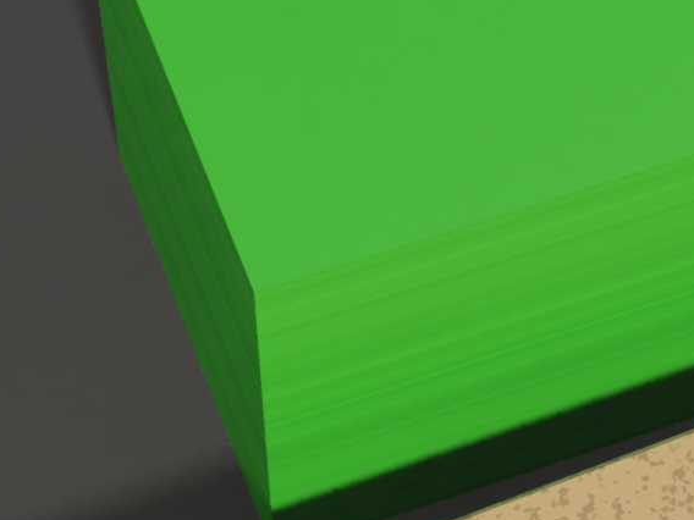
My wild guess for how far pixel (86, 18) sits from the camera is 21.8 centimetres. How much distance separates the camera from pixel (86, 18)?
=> Roughly 42 centimetres.
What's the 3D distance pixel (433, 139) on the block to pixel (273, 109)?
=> About 1.6 centimetres.
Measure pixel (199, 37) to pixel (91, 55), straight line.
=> They're about 6.9 centimetres apart.
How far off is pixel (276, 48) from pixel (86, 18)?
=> approx 7.5 centimetres
